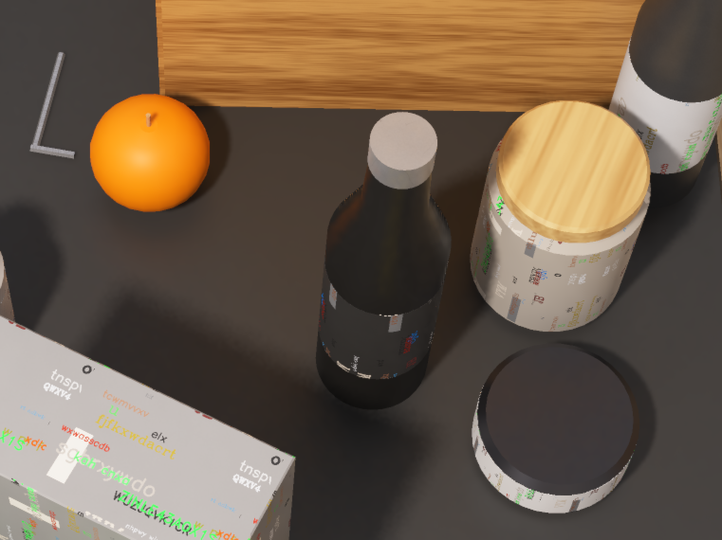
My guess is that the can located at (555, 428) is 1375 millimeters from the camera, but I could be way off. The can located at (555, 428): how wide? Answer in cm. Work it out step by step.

Distance ≈ 109.4 cm
Edges: (477, 402), (632, 454)
Size in pixels = √((632 − 477)² + (454 − 402)²) = 163 px
Focal length ≈ 2120 px
Physical size = distance × size in pixels / focal length = 109.4 × 163 / 2120 = 8.4 cm
